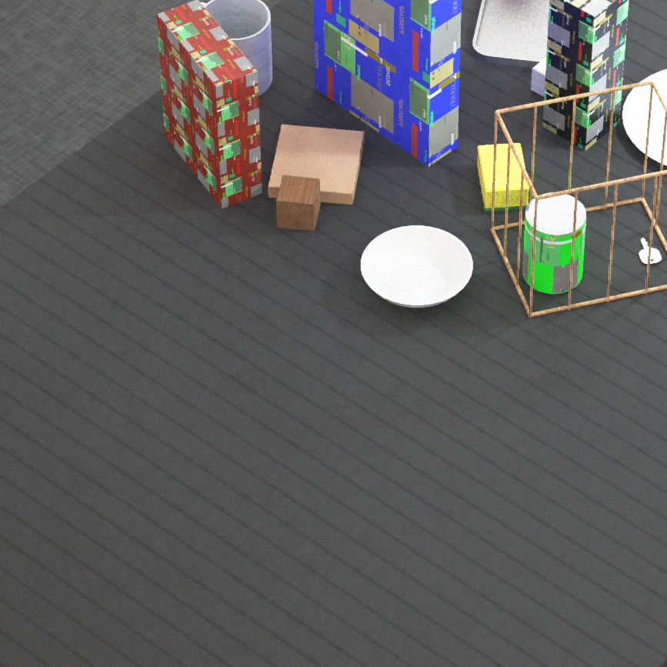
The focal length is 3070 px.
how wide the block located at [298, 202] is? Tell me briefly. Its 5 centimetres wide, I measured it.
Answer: 5 centimetres
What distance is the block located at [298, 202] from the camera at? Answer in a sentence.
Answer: That's 350 centimetres.
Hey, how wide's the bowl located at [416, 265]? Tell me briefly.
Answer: 13 centimetres
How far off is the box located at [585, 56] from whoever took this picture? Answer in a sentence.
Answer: That's 353 centimetres.
